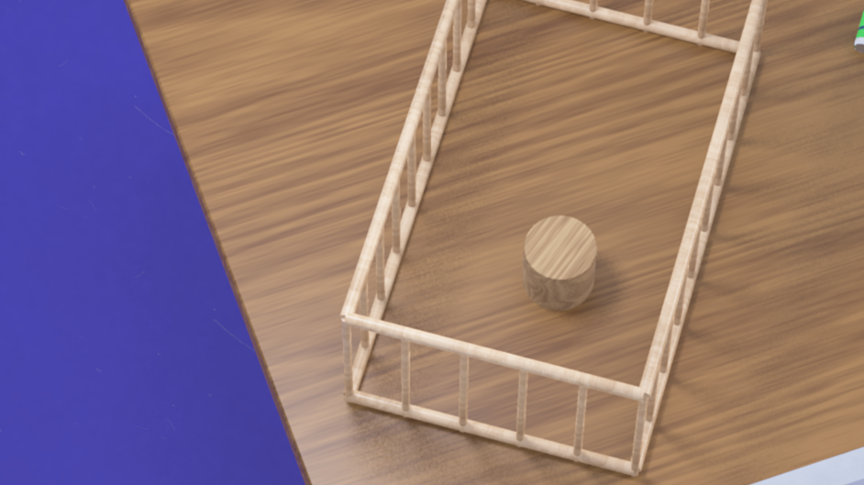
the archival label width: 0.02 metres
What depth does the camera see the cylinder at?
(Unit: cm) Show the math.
Actual span ≈ 5.7 cm
Edge pixels: (524, 261), (594, 264)
Span in the image = √((594 - 524)² + (264 - 261)²) = 70 px
Focal length ≈ 3620 px
Depth = focal length × actual span / span in the image = 3620 × 5.7 / 70 = 294.8 cm
